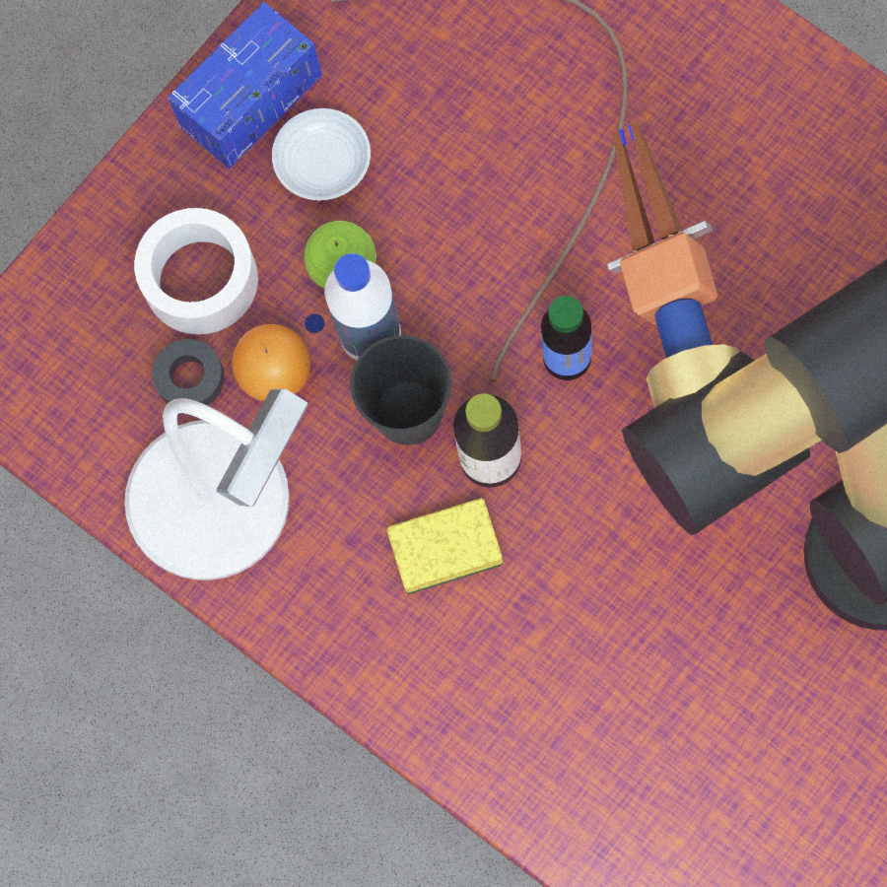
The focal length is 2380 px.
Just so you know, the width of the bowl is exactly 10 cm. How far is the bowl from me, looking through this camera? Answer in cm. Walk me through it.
True size = 10.0 cm (your figure)
Edge pixels: (272, 154), (370, 154)
Size in pixels = 370 - 272 = 98 px
Depth = focal length * true size / size in pixels = 2380 * 10.0 / 98 = 242.9 cm
